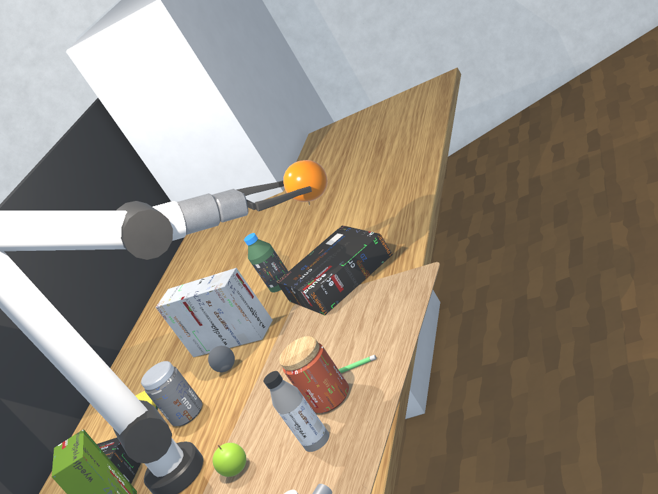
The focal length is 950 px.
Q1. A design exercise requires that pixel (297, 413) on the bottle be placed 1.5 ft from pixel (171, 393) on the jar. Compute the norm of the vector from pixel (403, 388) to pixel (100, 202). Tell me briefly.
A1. Close to 4 ft.

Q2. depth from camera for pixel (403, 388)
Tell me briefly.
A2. Estimated at 5.5 ft.

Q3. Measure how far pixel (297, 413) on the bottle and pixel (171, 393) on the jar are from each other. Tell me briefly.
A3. Close to 1.3 ft.

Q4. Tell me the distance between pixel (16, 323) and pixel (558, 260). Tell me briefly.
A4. Approximately 7.5 ft.

